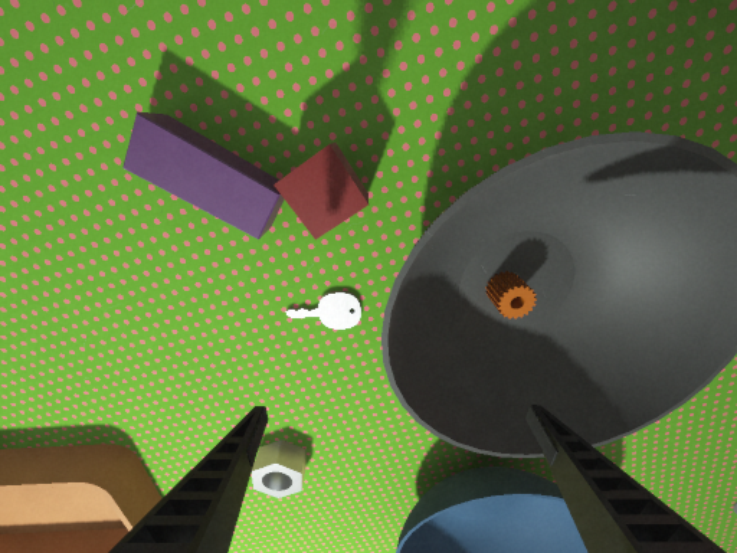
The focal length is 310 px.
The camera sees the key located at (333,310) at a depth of 19.6 centimetres.
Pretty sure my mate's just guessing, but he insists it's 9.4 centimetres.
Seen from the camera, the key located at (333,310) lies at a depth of 19.6 centimetres.
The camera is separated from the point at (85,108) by 15 centimetres.
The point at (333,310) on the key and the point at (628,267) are 17.3 centimetres apart.
